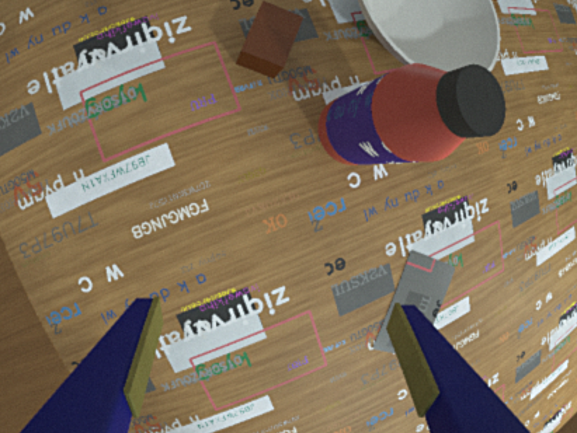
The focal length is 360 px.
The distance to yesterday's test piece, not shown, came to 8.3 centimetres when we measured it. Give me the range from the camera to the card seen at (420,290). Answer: 27.8 centimetres
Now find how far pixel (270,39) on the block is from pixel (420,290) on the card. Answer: 21.9 centimetres
